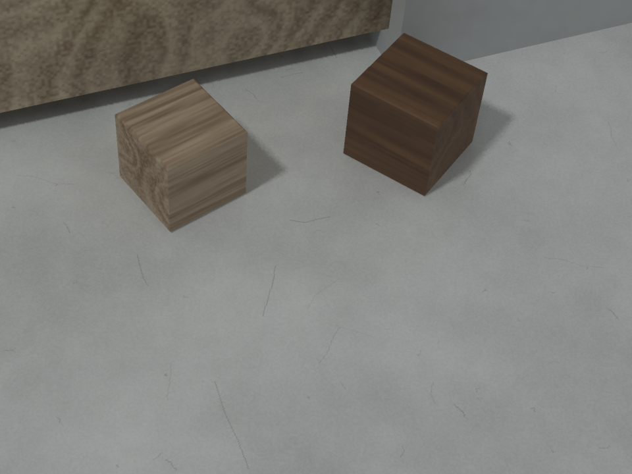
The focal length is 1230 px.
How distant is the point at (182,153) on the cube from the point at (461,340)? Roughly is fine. Straight-line distance, the point at (182,153) on the cube to the point at (461,340): 10 cm.
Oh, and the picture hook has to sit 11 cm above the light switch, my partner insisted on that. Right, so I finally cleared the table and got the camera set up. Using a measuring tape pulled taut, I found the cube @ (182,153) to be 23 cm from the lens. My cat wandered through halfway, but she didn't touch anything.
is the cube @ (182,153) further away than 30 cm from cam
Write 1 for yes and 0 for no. 0
